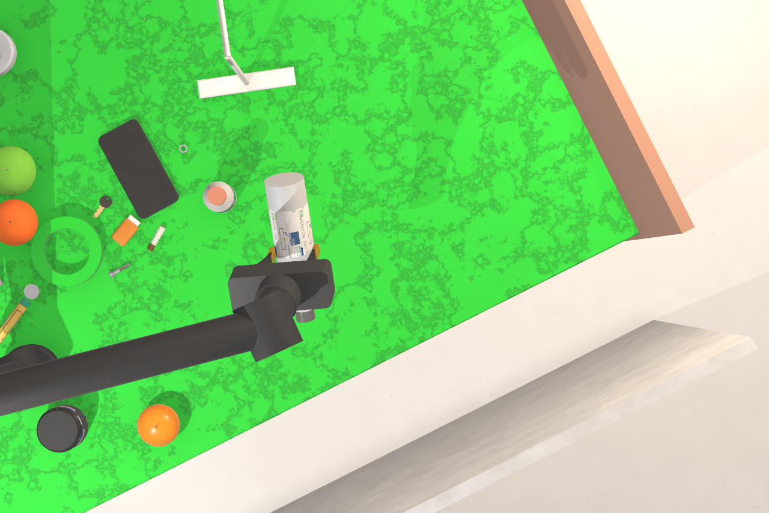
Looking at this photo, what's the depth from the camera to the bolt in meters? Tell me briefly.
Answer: The bolt is at a depth of 3.4 metres.
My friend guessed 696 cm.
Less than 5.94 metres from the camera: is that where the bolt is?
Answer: yes
